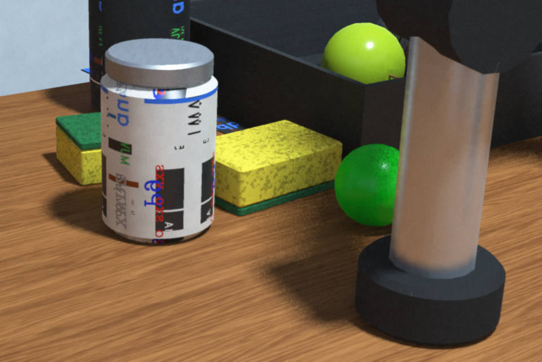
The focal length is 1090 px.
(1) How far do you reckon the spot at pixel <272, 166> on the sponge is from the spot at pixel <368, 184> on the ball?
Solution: Around 7.7 cm
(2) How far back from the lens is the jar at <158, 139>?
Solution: Around 68.4 cm
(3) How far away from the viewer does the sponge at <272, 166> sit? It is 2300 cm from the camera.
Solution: It looks closer to 76.9 cm, so I'd double-check that 2300 cm.
